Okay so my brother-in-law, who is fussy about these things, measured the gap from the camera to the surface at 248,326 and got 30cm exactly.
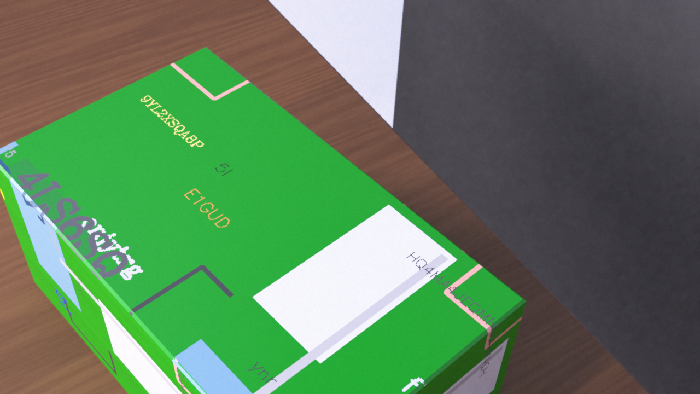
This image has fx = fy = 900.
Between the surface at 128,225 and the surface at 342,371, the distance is 9.9cm.
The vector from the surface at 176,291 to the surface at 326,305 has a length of 5.2cm.
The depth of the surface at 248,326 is 30cm.
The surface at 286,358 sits 29.2cm from the camera.
